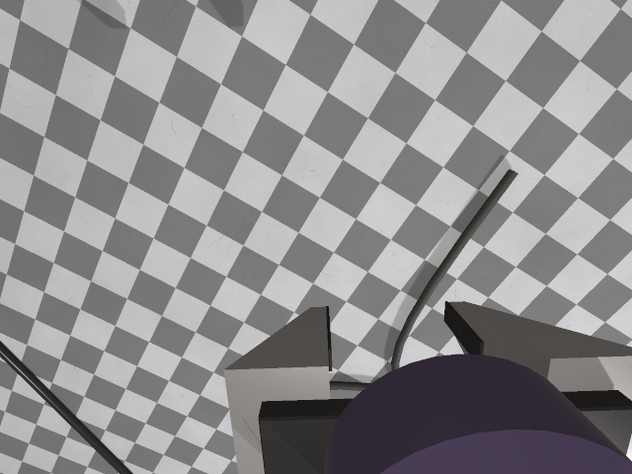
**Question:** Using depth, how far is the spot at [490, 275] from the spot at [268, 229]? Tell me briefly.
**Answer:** Estimated: 15.6 centimetres.

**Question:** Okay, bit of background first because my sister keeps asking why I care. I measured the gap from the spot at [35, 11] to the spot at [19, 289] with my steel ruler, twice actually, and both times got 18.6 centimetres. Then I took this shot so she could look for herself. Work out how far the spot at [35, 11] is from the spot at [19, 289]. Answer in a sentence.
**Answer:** It's 18.6 centimetres.

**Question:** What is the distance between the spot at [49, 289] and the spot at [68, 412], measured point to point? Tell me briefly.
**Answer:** 11.7 centimetres

